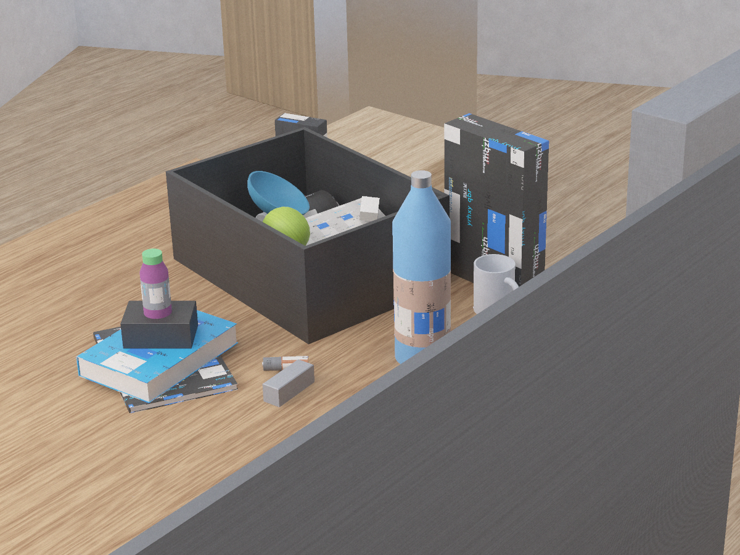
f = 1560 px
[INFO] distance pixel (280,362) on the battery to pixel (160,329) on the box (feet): 0.6
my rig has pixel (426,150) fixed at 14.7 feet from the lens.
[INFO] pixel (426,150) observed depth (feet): 14.7
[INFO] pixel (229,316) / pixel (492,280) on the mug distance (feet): 1.6
